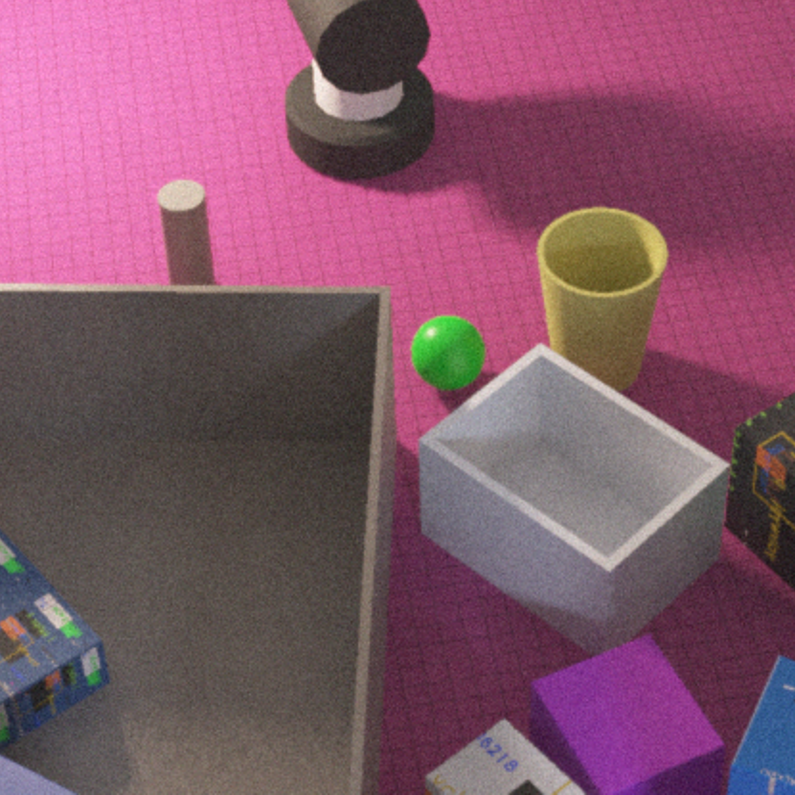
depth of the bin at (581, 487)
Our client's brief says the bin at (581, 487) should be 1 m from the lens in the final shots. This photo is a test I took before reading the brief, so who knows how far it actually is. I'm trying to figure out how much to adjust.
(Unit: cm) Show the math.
Physical size ≈ 15.5 cm
Endpoints: (454, 412), (691, 581)
Size in pixels = √((691 - 454)² + (581 - 412)²) = 291 px
Focal length ≈ 2310 px
Distance = focal length × physical size / size in pixels = 2310 × 15.5 / 291 = 123.0 cm
